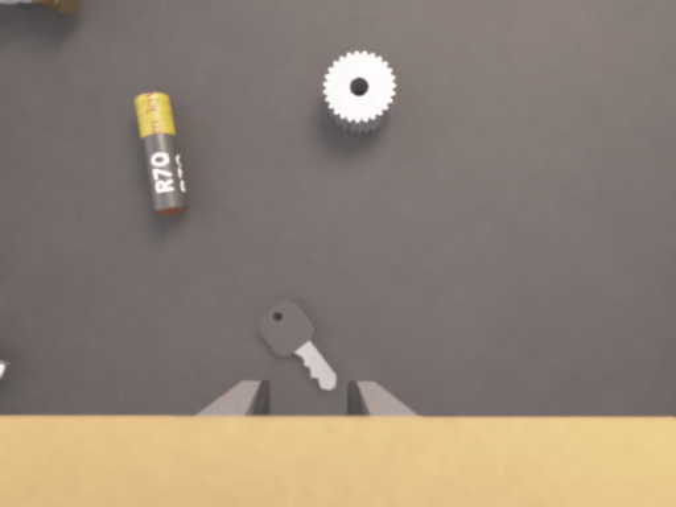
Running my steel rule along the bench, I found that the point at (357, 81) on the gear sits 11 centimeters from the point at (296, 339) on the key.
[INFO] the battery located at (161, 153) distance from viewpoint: 22 centimeters
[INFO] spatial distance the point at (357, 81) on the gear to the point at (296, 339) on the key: 11 centimeters
